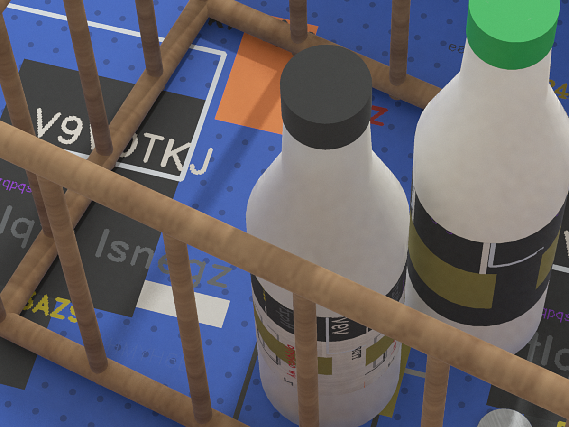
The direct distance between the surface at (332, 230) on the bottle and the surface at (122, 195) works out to 8cm.
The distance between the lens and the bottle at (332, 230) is 70cm.
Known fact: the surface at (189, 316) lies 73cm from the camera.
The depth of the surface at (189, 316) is 73cm.
